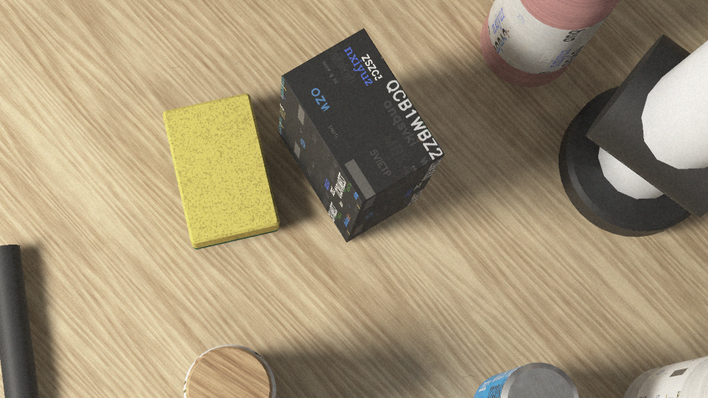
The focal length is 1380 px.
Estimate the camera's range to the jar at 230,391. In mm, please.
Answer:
914 millimeters
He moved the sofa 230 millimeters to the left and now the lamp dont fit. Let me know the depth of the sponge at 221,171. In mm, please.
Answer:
1037 millimeters
